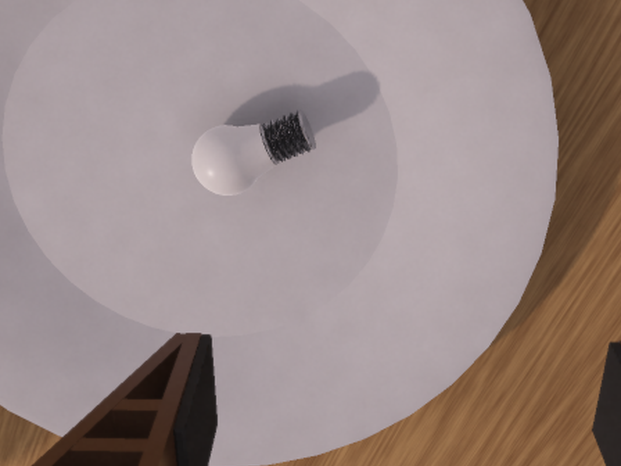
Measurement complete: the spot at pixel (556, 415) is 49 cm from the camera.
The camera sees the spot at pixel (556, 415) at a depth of 49 cm.
